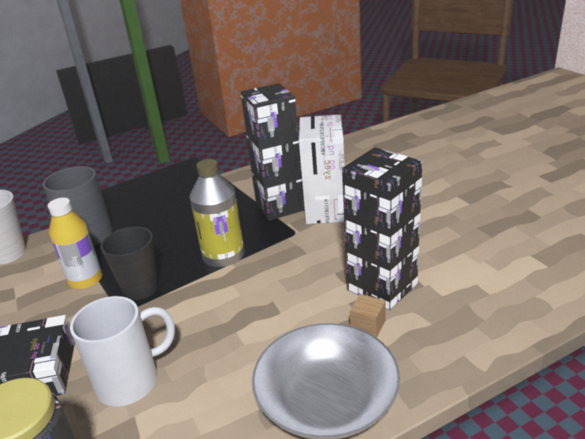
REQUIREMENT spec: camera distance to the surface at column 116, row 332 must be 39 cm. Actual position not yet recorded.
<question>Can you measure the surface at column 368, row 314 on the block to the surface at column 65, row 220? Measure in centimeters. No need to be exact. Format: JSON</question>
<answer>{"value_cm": 45}</answer>
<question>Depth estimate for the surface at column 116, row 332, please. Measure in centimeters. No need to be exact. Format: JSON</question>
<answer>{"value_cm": 72}</answer>
